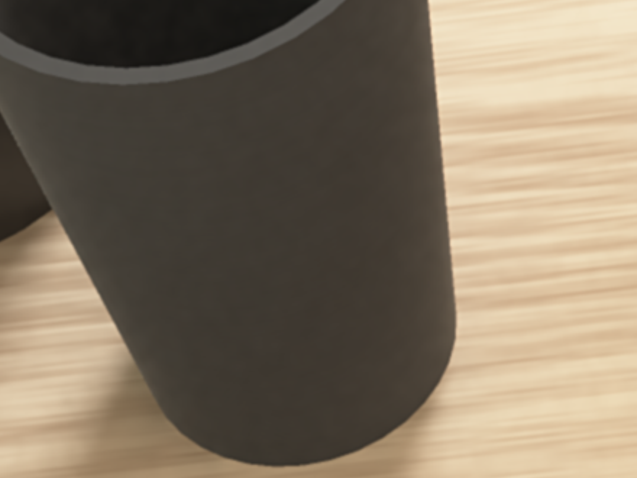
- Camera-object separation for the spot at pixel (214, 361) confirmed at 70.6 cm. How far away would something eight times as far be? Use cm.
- 564.8 cm
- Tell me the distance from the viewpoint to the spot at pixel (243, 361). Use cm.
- 70.5 cm
